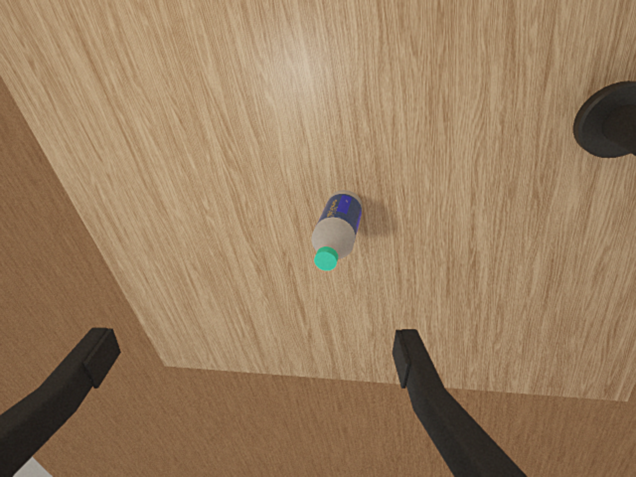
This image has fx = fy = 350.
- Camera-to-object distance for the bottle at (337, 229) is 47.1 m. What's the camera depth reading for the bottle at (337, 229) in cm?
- 47.1 m can't be right. It looks like about 47.1 centimeters.
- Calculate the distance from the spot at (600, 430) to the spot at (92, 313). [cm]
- 321.2 centimeters
